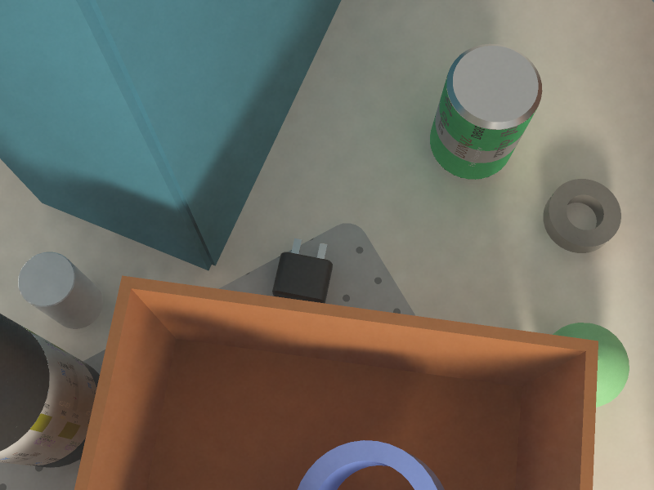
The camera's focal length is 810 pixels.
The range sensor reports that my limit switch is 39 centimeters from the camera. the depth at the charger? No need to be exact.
67 centimeters.
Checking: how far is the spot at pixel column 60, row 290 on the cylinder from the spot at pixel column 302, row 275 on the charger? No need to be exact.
19 centimeters.
